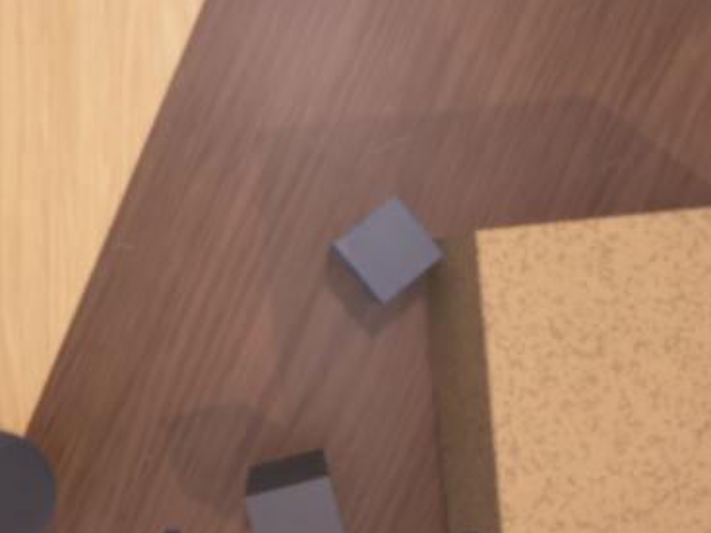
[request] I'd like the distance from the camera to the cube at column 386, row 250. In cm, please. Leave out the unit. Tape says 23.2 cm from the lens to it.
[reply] 23.2
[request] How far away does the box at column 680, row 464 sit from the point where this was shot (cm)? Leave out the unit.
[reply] 20.6
